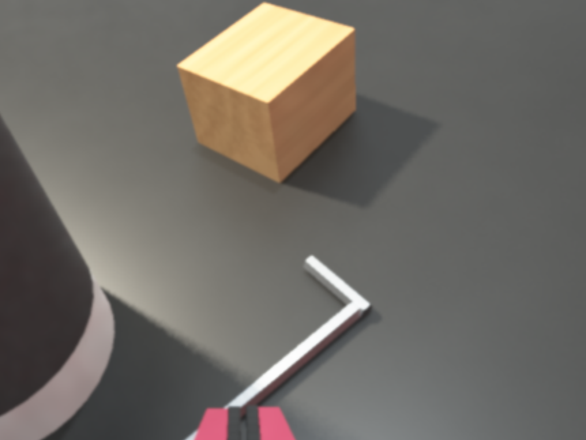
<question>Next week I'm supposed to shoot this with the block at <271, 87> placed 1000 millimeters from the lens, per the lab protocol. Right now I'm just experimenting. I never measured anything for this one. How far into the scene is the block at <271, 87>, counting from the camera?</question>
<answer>That's 146 millimeters.</answer>
